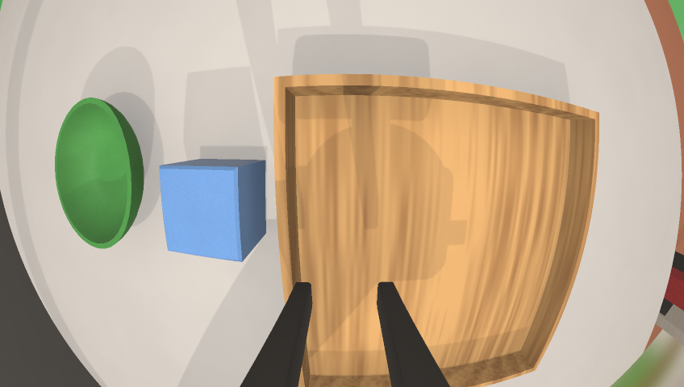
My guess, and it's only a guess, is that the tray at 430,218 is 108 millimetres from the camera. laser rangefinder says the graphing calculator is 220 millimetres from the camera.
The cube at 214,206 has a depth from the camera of 85 millimetres.
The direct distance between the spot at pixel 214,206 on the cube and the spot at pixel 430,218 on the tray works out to 92 millimetres.
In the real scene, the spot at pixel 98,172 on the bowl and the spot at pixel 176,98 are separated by 75 millimetres, point to point.
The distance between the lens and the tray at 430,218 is 118 millimetres.
